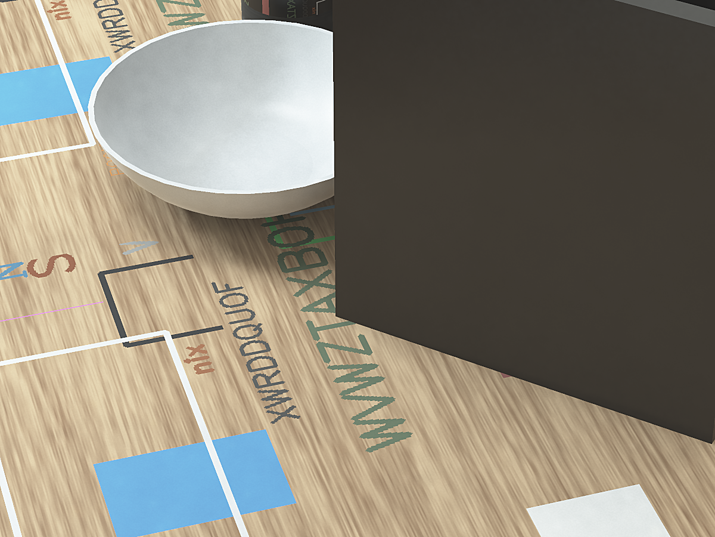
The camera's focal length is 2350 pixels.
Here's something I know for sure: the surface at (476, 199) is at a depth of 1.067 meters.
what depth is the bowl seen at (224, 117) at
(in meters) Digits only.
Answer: 1.283
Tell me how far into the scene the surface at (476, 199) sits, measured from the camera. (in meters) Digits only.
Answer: 1.067
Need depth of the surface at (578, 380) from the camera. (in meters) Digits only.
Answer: 1.097
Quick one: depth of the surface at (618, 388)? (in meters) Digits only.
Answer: 1.087
